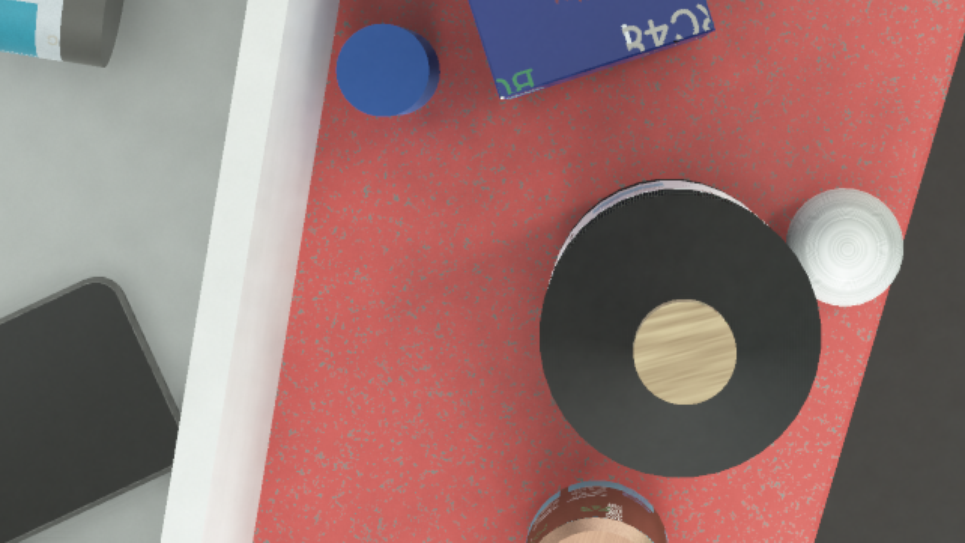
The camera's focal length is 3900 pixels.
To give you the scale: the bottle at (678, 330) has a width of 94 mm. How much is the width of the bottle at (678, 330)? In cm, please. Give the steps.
Actual span ≈ 9.4 cm (given)
Answer: 9.4 cm
